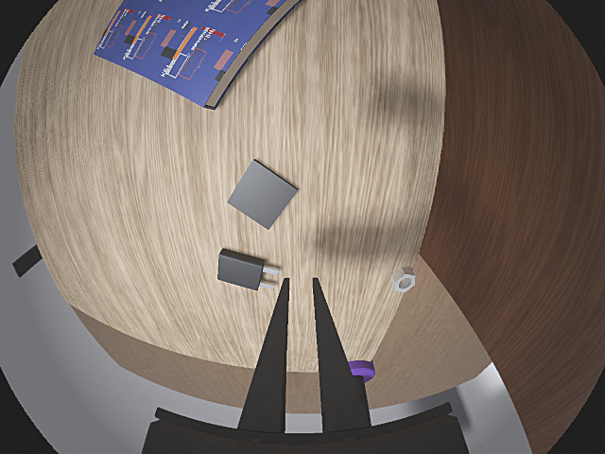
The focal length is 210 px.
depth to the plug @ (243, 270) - 206 mm
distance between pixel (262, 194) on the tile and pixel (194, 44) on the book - 149 mm
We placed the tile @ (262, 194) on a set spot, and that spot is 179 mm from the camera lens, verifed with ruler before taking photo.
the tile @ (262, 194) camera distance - 179 mm
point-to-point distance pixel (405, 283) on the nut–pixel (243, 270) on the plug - 187 mm
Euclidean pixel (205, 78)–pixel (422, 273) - 1614 mm
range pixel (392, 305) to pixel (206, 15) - 376 mm
